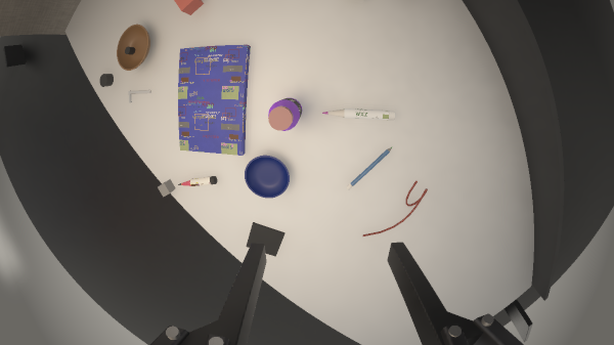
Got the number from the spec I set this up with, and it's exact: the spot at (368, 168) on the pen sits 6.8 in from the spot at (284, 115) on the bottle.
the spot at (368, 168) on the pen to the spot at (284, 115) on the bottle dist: 6.8 in
